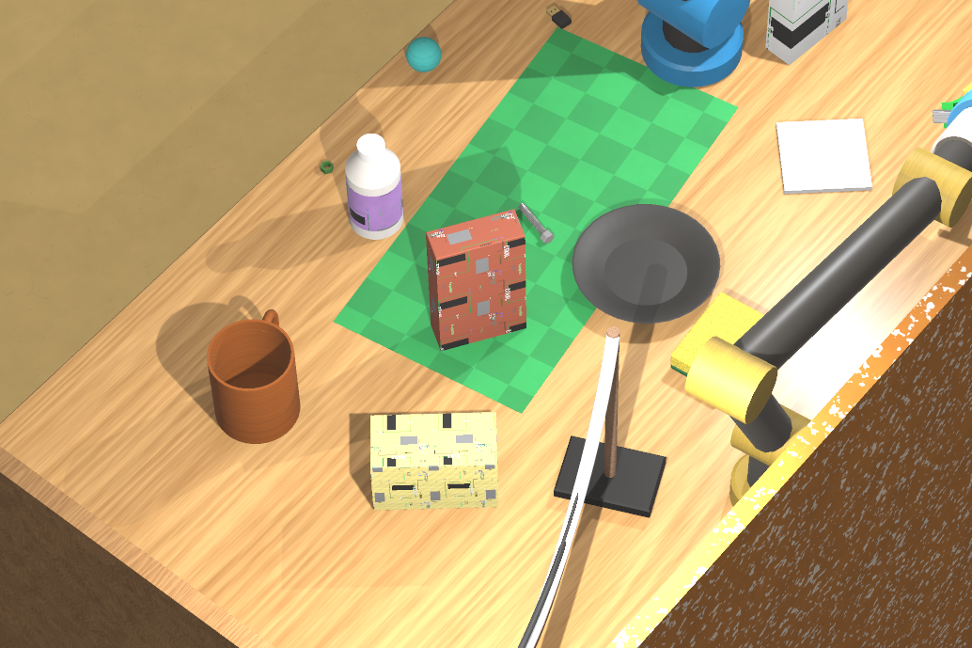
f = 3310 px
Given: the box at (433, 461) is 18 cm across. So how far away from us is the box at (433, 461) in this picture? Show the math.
Physical span ≈ 18.0 cm, as given
Edge pixels: (370, 462), (496, 459)
Apparent span = √((496 - 370)² + (462 - 459)²) = 126 px
Distance = focal length × physical span / apparent span = 3310 × 18.0 / 126 = 472.9 cm
